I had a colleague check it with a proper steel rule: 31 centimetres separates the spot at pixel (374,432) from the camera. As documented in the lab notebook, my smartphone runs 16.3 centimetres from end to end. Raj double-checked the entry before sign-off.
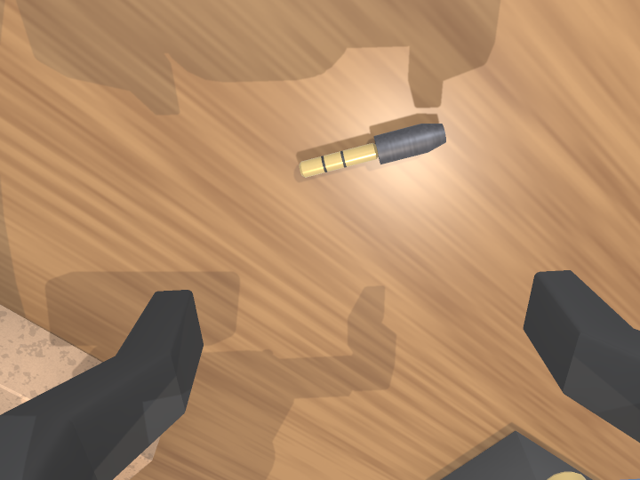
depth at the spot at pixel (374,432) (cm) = 31
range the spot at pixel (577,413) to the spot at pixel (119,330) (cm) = 28.5
